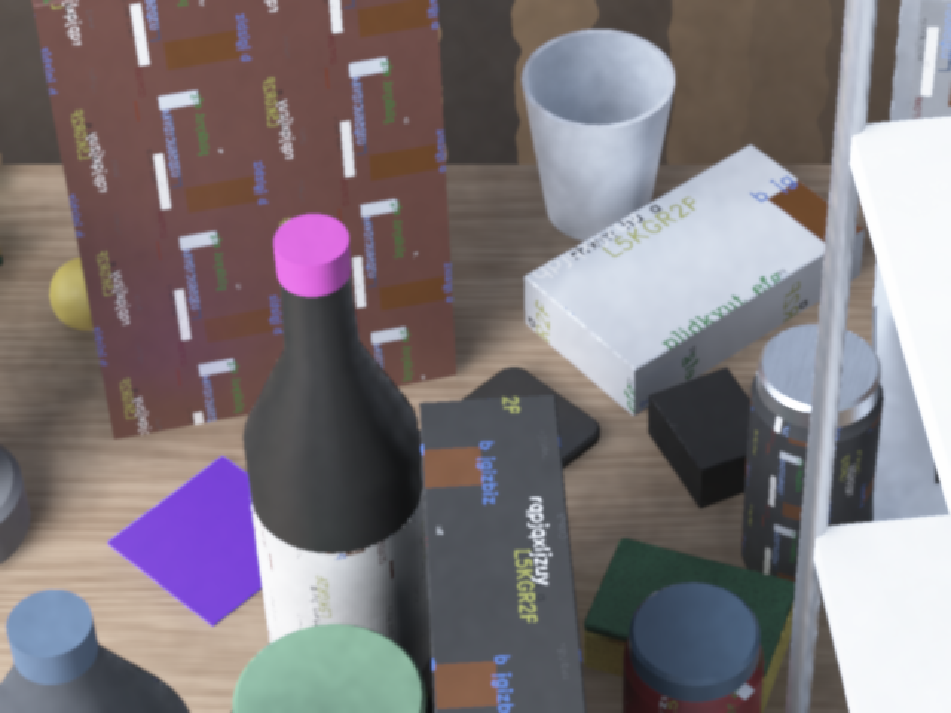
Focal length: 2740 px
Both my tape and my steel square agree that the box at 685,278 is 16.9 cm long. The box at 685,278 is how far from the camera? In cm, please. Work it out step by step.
True size = 16.9 cm, as given
Endpoints: (564, 356), (820, 196)
Size in pixels = sqrt((820 - 564)**2 + (356 - 196)**2) = 302 px
Depth = focal length * true size / size in pixels = 2740 * 16.9 / 302 = 153.3 cm
